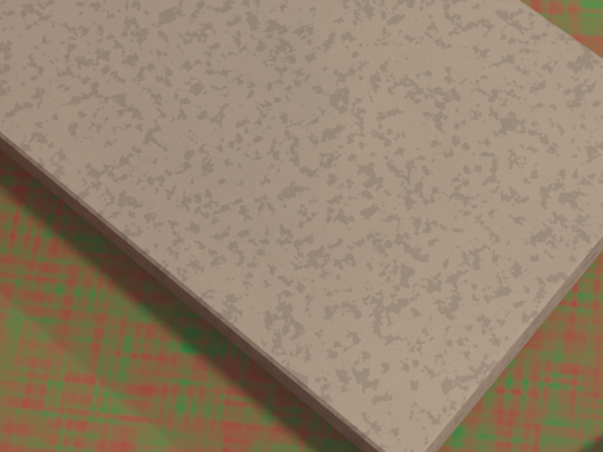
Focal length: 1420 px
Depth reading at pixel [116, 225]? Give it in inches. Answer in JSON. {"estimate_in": 11.8}
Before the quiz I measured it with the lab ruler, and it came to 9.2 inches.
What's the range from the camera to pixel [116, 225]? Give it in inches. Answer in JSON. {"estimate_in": 9.2}
